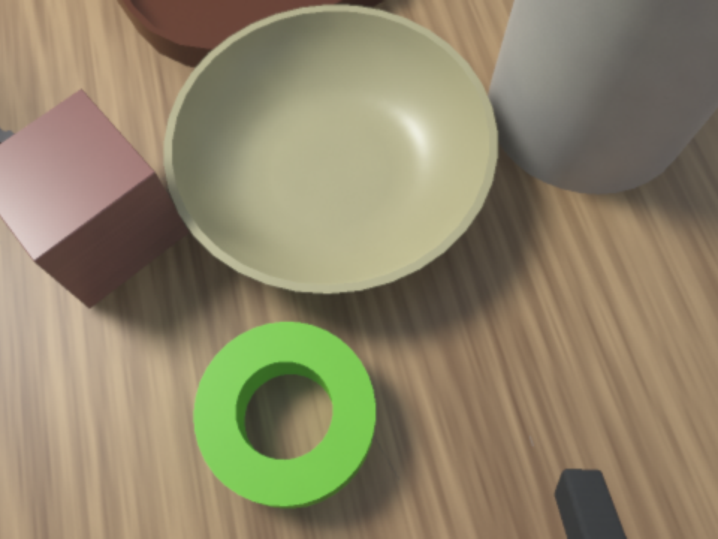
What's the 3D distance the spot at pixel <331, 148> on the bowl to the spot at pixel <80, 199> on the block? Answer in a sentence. They're about 4 inches apart.
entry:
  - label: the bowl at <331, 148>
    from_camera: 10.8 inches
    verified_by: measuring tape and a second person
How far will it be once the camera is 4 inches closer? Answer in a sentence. That comes to 6.8 inches.
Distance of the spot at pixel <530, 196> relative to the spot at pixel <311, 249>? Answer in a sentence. It comes to 3.5 inches.
